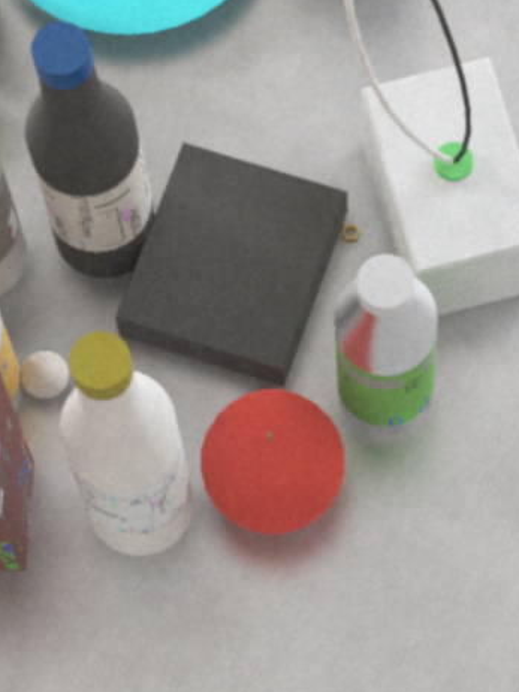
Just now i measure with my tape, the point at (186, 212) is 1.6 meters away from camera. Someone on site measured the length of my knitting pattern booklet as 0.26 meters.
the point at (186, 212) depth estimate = 1.6 meters
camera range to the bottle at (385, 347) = 1.46 meters
